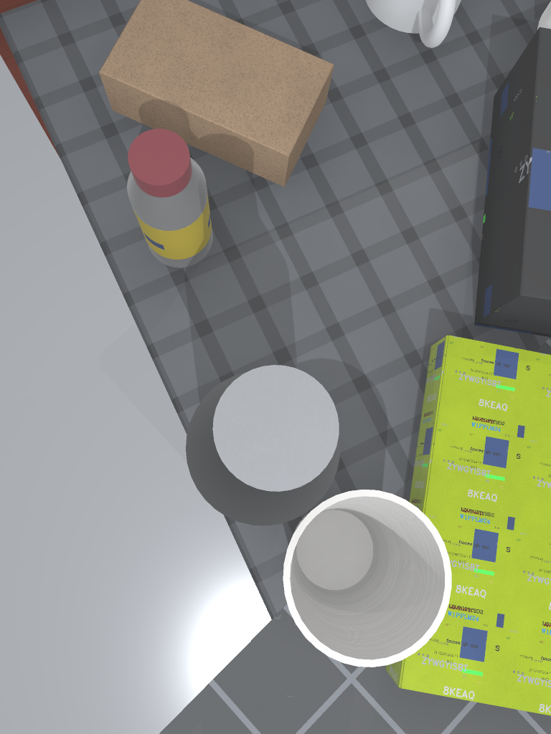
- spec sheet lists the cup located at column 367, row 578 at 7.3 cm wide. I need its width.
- 7.3 cm
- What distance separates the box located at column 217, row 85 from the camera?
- 36.7 cm
